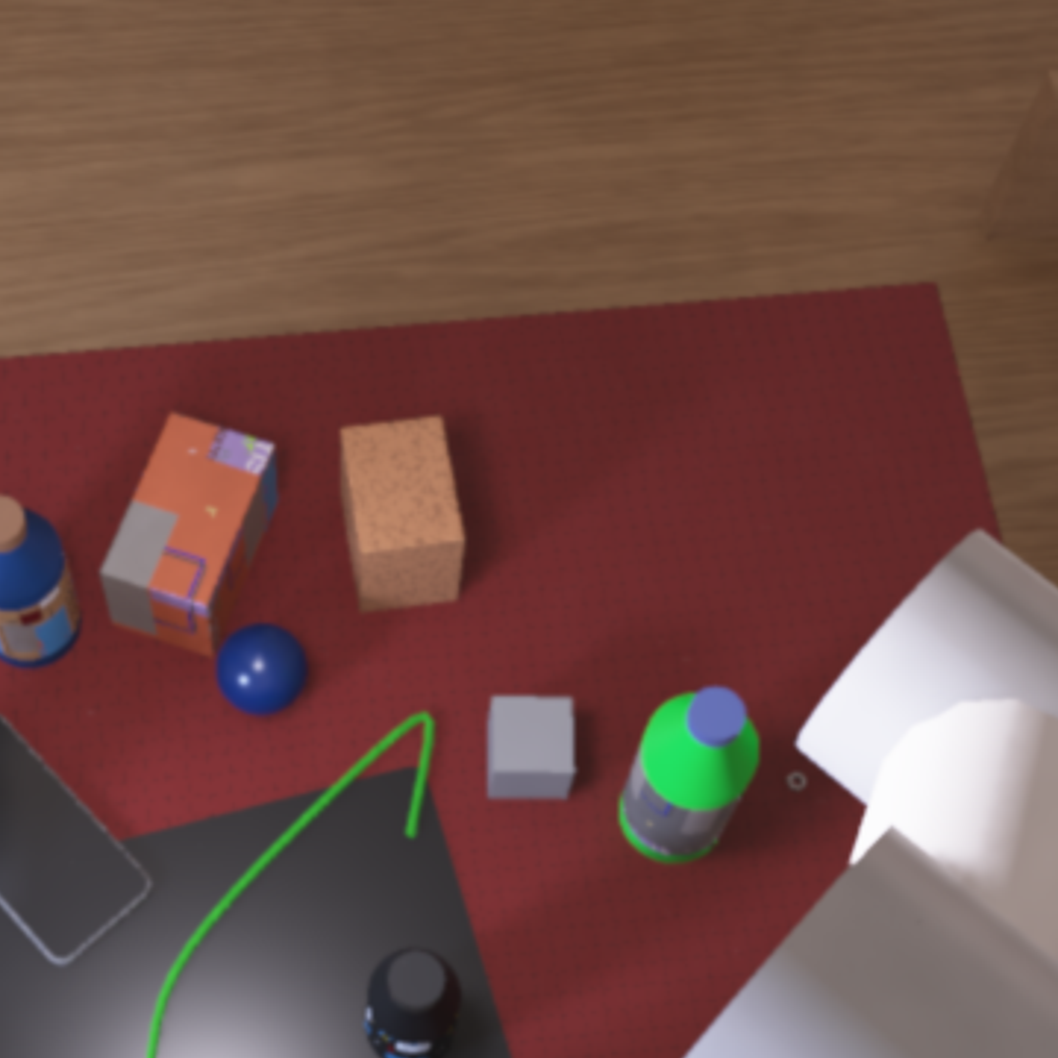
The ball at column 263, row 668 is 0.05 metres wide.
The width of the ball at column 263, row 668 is 0.05 metres.
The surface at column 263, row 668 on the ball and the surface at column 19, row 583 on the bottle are 0.14 metres apart.
